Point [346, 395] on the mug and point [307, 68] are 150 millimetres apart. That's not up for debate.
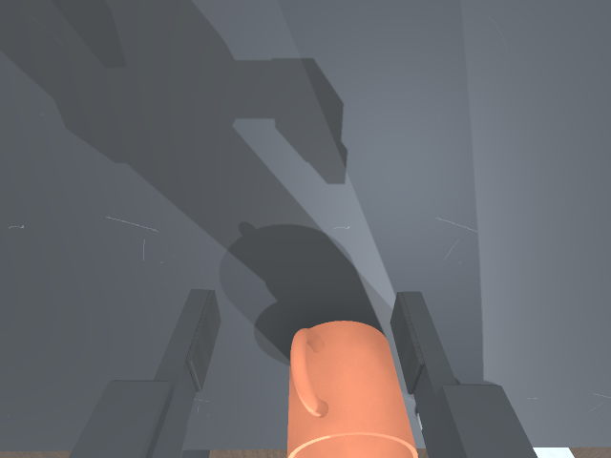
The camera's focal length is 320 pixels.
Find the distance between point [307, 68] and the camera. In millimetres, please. 121
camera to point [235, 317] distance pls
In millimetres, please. 197
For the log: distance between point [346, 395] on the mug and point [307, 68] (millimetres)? 150
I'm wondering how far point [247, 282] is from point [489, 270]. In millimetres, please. 134
